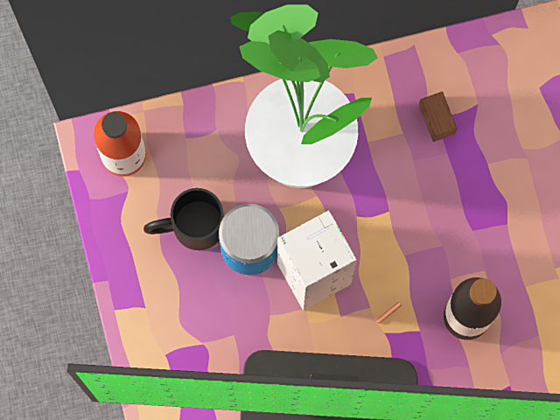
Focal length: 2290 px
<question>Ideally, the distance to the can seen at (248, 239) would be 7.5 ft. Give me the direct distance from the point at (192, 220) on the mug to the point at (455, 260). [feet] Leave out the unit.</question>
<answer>1.1</answer>
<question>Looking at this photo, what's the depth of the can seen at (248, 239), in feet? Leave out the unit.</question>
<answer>9.2</answer>
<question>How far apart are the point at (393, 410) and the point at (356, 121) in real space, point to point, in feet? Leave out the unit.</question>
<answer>1.3</answer>
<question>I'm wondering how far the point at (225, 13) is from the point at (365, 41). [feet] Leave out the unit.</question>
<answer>1.3</answer>
